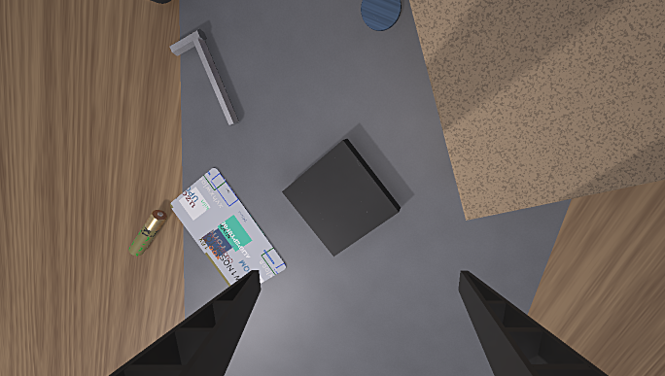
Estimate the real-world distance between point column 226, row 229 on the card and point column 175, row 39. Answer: approx. 0.128 m
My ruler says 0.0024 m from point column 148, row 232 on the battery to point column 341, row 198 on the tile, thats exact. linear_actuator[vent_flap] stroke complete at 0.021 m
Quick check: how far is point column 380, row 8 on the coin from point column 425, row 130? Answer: approx. 0.068 m
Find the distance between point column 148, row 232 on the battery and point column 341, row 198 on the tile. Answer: About 0.156 m, going by the photo. Is 0.0024 m a typo?
